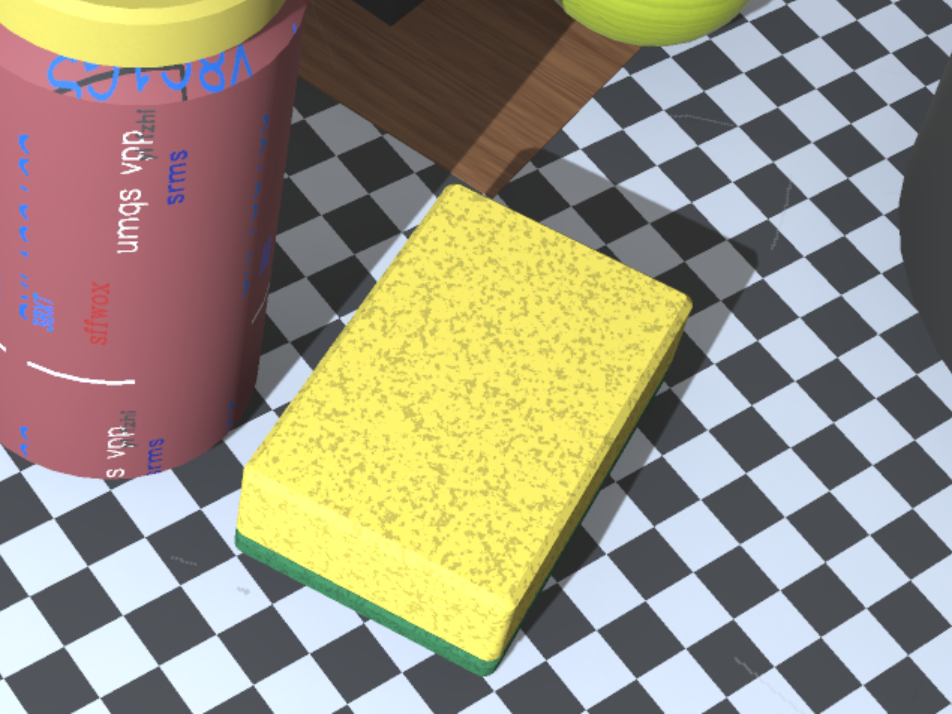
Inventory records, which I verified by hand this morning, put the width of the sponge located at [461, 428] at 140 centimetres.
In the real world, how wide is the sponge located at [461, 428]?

140 centimetres can't be right. It looks like about 6.9 centimetres.

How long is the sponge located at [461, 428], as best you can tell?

10.5 centimetres

